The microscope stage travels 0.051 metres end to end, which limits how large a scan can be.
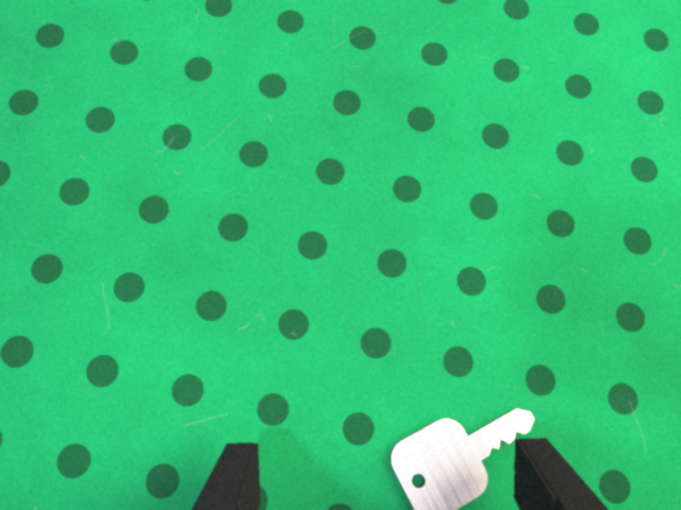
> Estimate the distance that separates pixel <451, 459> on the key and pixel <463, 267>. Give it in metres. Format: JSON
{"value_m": 0.057}
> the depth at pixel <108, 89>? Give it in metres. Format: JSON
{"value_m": 0.194}
